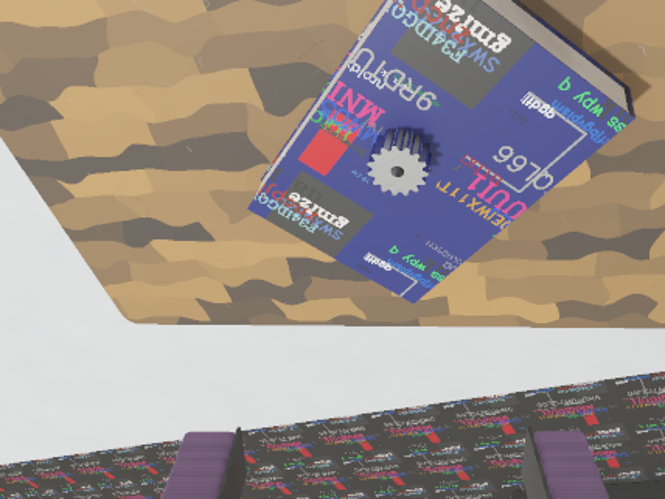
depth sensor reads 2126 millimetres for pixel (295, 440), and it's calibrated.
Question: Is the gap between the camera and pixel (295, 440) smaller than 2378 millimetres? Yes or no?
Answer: yes

